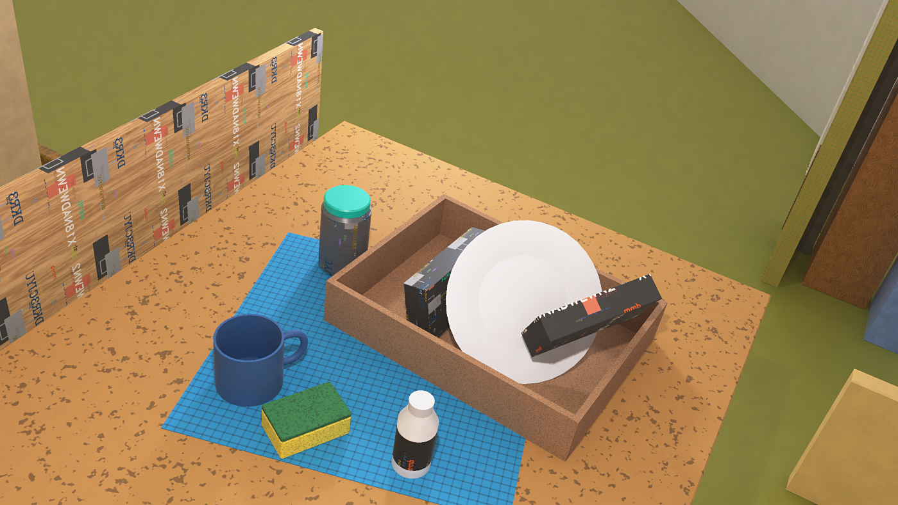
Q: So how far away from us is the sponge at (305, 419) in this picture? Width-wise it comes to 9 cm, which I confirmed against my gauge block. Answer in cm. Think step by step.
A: Physical size ≈ 9.0 cm (your figure)
Opposite edges: (296, 393), (316, 445)
Size in pixels = √((316 - 296)² + (445 - 393)²) = 56 px
Focal length ≈ 860 px
Distance = focal length · physical size / size in pixels = 860 · 9.0 / 56 = 138.2 cm
